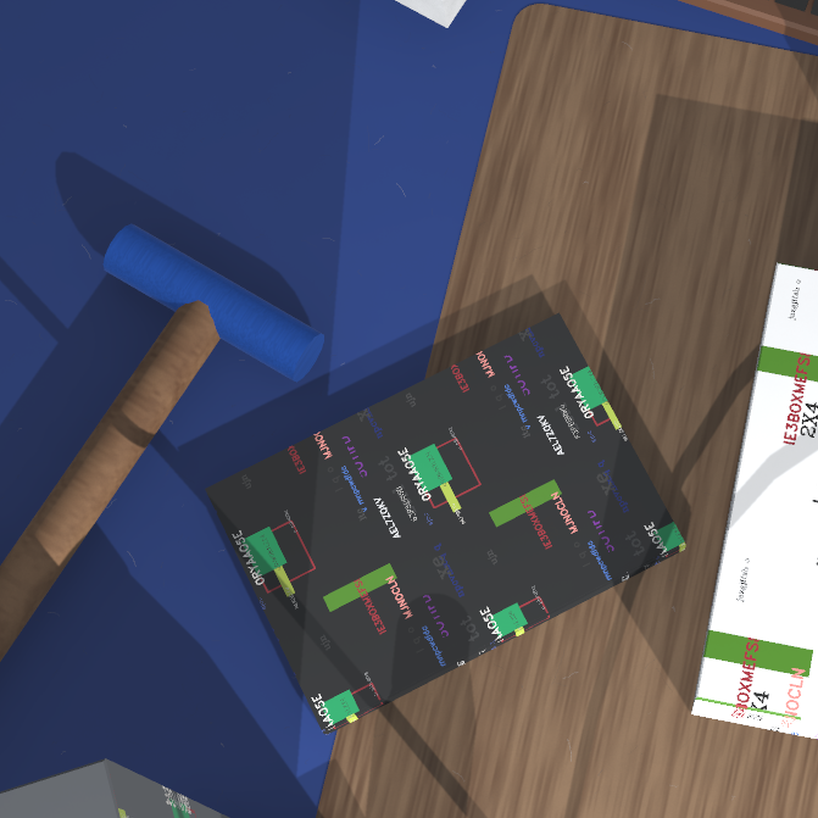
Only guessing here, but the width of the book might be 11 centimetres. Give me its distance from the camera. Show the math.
Actual size ≈ 13.0 cm
Opposite edges: (385, 400), (506, 642)
Size in the image = √((506 − 385)² + (642 − 400)²) = 271 px
Focal length ≈ 2060 px
Depth = focal length × actual size / size in the image = 2060 × 13.0 / 271 = 98.8 cm
